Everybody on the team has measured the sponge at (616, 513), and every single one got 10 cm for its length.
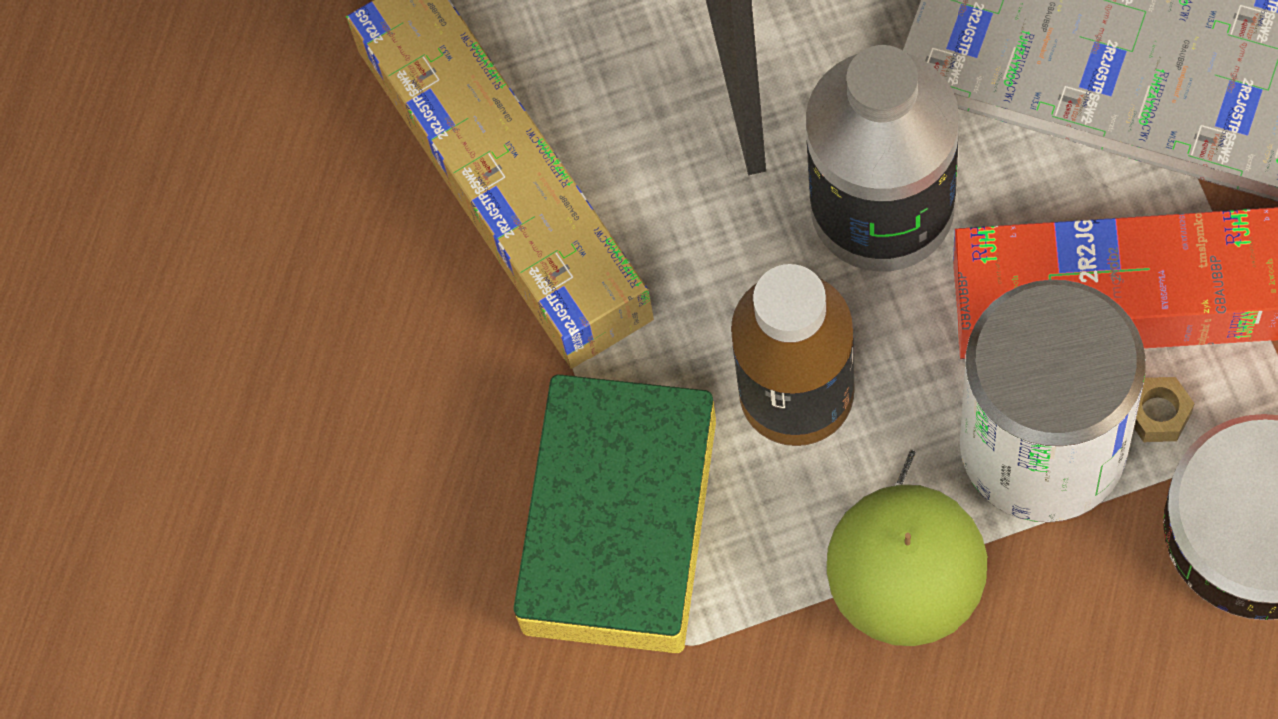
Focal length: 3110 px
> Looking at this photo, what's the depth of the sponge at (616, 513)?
117 cm.
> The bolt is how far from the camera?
119 cm.
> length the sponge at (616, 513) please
10 cm.
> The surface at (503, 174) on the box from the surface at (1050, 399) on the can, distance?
25 cm.
